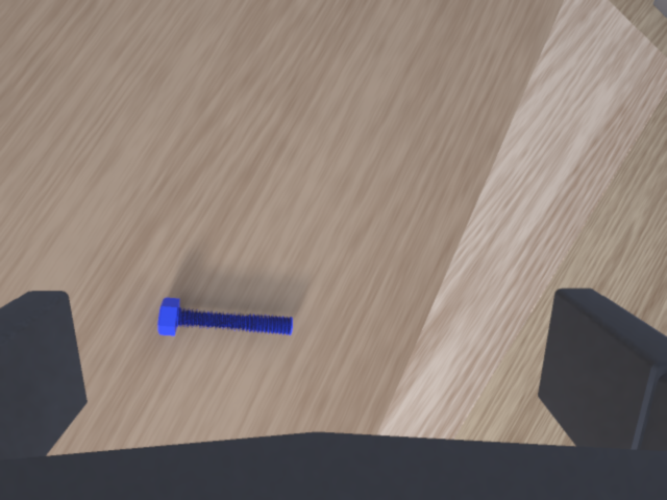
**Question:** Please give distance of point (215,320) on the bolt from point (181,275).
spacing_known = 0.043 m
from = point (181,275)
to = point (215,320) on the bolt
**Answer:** 0.043 m, going by the figure you gave.

